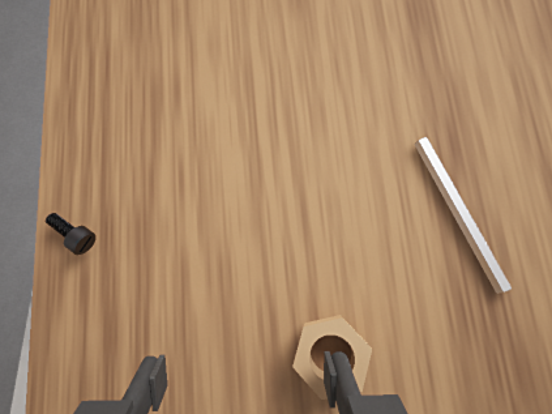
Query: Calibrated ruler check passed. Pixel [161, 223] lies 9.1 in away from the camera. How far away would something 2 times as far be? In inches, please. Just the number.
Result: 18.2
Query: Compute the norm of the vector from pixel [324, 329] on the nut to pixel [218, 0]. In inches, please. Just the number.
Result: 9.4
